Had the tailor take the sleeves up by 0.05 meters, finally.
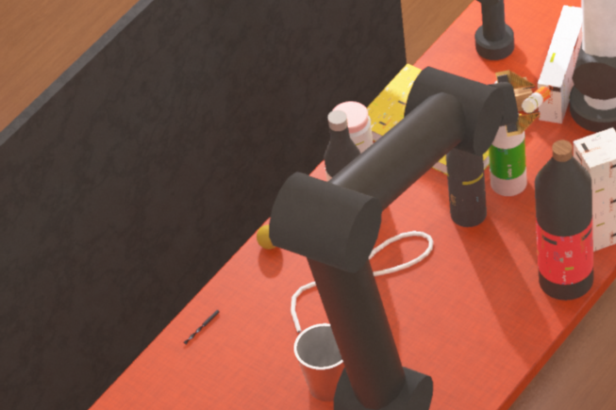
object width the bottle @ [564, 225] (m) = 0.09
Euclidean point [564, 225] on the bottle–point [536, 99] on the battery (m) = 0.2
